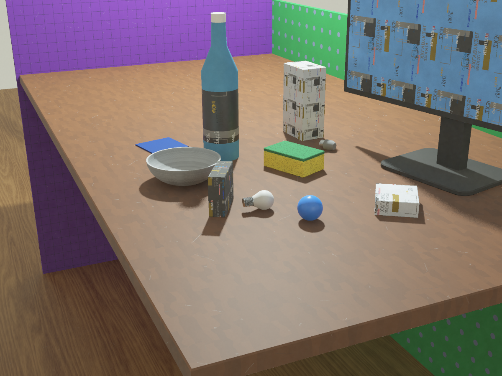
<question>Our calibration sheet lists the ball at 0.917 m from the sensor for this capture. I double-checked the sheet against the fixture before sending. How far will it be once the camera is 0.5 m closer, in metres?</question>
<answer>It works out to 0.417 m.</answer>
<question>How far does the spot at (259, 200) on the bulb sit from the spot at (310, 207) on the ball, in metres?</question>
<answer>Straight line: 0.081 m.</answer>
